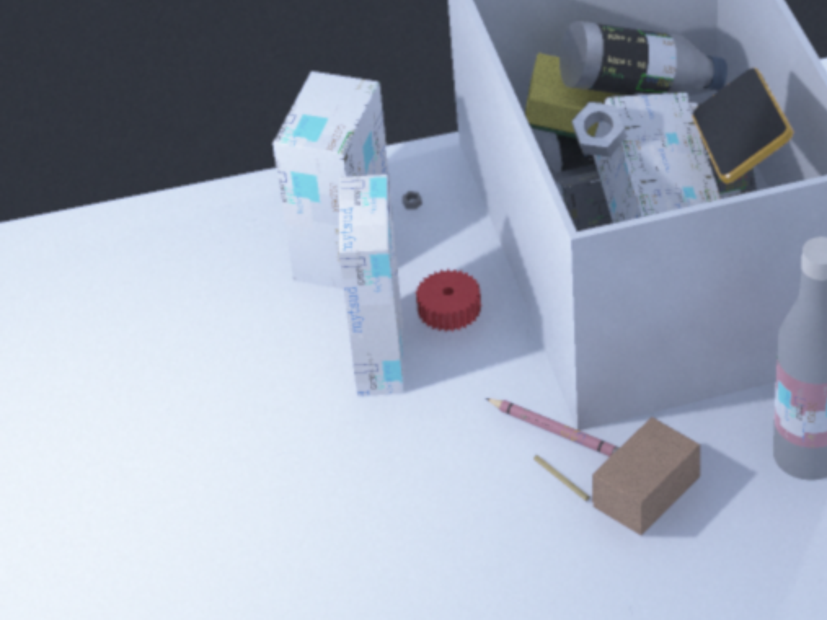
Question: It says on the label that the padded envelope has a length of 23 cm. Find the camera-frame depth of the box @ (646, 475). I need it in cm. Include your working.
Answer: True span ≈ 9.0 cm
Edge pixels: (606, 515), (685, 435)
Span in pixels = √((685 − 606)² + (515 − 435)²) = 112 px
Focal length ≈ 2390 px
Distance = focal length × true span ÷ span in pixels = 2390 × 9.0 ÷ 112 = 192.1 cm
